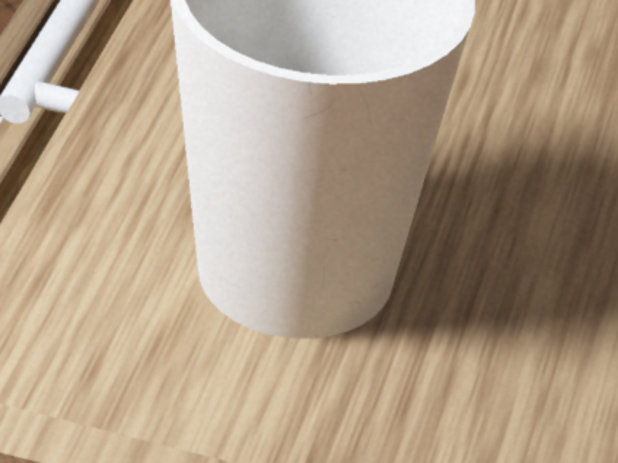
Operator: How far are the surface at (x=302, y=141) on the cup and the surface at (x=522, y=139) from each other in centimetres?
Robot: About 14 cm, straight-line.
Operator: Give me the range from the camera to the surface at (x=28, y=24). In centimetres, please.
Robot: The camera is 107.6 cm from the surface at (x=28, y=24).
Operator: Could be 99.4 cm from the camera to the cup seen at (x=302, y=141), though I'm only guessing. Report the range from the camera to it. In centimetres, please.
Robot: Somewhere near 60.4 cm.
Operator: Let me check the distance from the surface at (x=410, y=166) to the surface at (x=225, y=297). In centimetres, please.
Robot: The distance is about 6.6 cm.
